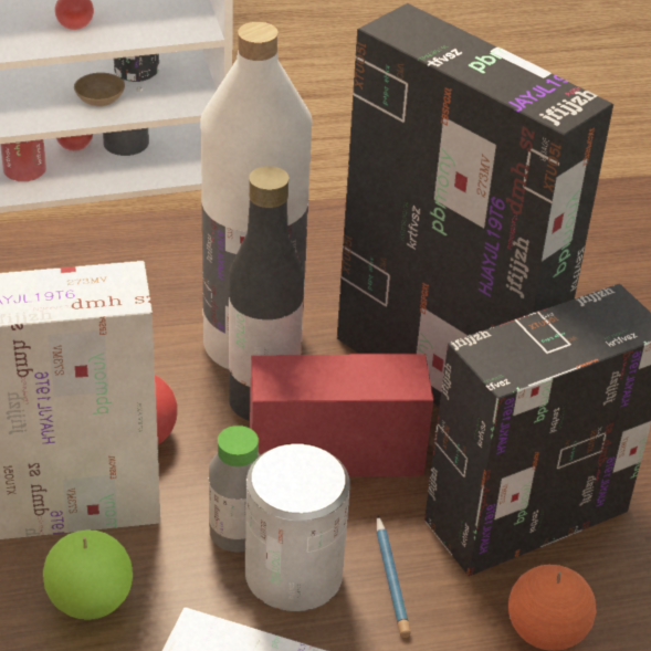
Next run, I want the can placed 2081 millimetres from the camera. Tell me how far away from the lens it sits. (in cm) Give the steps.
Real span: about 12.5 cm
Endpoints: (295, 611), (299, 446)
Apparent span = sqrt((299 - 295)^2 + (611 - 446)^2) = 165 px
Focal length: about 1550 px
Depth = focal length * real span / apparent span = 1550 * 12.5 / 165 = 117.4 cm
